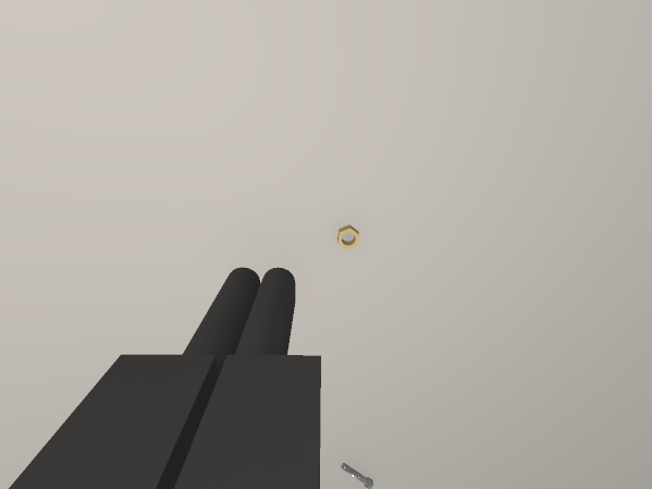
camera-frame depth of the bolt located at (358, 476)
Looks like 22.8 cm.
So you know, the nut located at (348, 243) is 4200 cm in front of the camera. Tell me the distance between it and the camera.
It looks closer to 16 cm, so I'd double-check that 4200 cm.
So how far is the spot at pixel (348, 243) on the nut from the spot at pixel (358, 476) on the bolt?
Roughly 17.5 cm.
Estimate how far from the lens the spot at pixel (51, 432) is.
Close to 21.4 cm.
